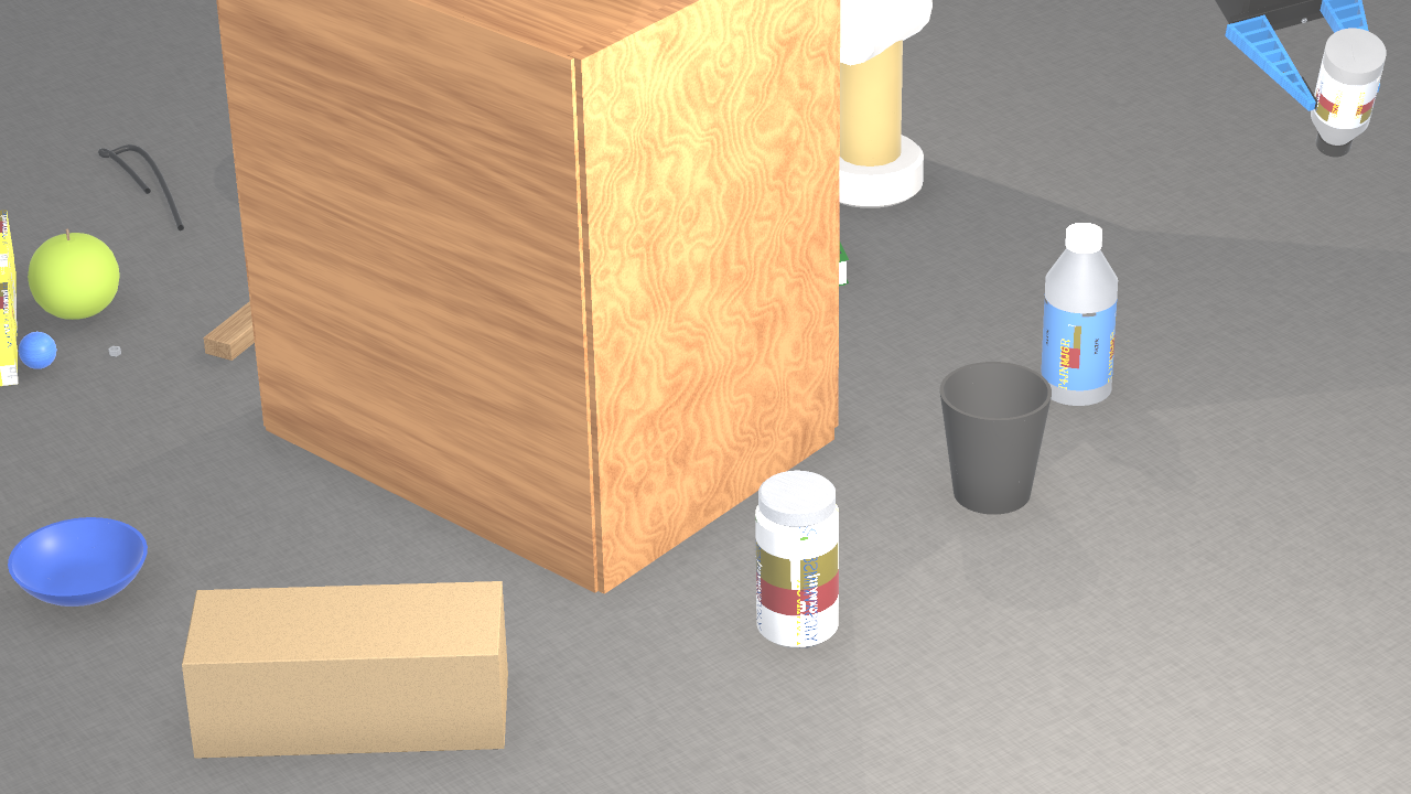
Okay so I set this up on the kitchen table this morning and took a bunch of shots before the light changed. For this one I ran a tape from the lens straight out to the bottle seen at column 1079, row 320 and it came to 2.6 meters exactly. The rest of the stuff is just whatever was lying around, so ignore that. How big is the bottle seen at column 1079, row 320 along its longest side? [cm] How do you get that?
Distance from the camera ≈ 260.0 cm (given)
Endpoints: (1074, 405), (1084, 223)
Size in pixels = sqrt((1084 - 1074)^2 + (405 - 223)^2) = 182 px
Focal length ≈ 3080 px
Real size = distance from the camera * size in pixels / focal length = 260.0 * 182 / 3080 = 15.4 cm
